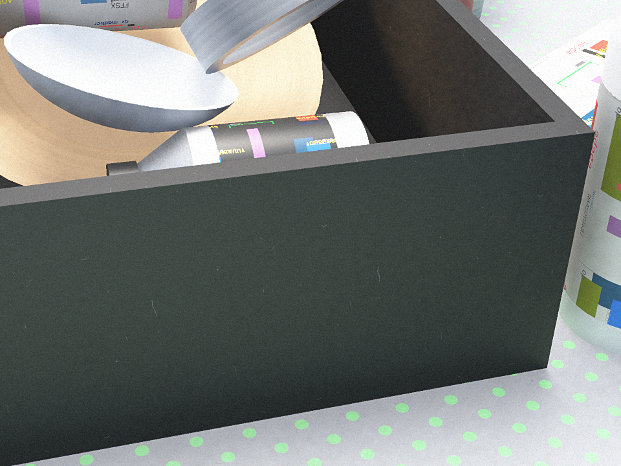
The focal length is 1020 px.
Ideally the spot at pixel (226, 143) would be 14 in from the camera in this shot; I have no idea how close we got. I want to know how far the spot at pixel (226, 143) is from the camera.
The depth of the spot at pixel (226, 143) is 17.7 in.
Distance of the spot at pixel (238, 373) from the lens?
The spot at pixel (238, 373) is at a depth of 16 in.
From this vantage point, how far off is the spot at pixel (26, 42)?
The spot at pixel (26, 42) has a depth from the camera of 19.3 in.
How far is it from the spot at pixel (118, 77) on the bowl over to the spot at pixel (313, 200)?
Straight-line distance, the spot at pixel (118, 77) on the bowl to the spot at pixel (313, 200): 7.8 in.
